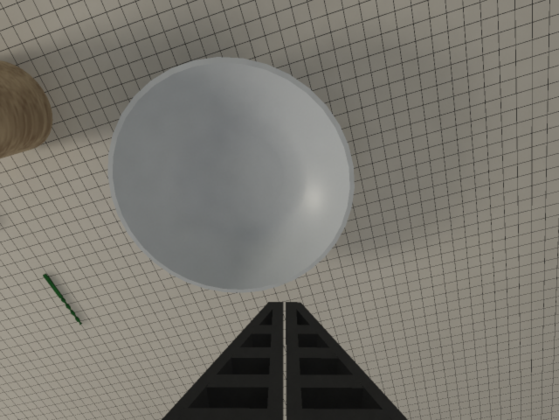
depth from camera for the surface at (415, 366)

The camera is 32.1 cm from the surface at (415, 366).

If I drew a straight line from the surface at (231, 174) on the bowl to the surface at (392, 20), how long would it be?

I get 14.8 cm.

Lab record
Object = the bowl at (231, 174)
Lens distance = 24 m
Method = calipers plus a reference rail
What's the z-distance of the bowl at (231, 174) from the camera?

It looks closer to 24.3 cm, so I'd double-check that 24 m.

